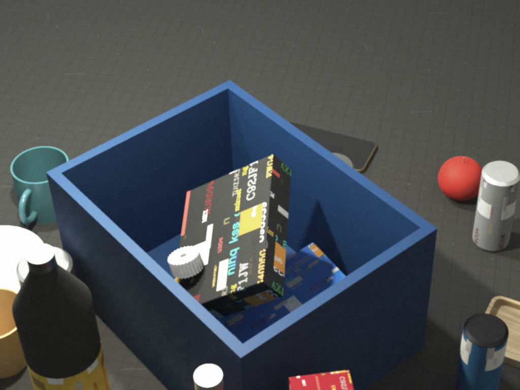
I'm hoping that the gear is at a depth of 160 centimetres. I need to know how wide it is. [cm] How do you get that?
Depth: about 129.9 cm
Endpoints: (170, 267), (201, 257)
Size in pixels = sqrt((201 - 170)^2 + (267 - 257)^2) = 33 px
Focal length: about 1060 px
Physical size = depth * size in pixels / focal length = 129.9 * 33 / 1060 = 4.0 cm
